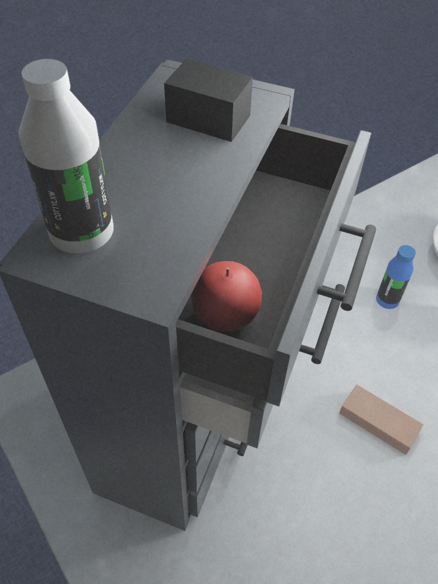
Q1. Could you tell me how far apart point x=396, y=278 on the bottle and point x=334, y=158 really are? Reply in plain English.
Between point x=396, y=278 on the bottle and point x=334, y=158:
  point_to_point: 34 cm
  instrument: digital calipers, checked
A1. I get 34 cm.

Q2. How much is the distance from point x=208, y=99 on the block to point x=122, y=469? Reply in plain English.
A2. I get 35.1 cm.

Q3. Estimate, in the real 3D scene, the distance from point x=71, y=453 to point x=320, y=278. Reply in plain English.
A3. Straight line: 44 cm.

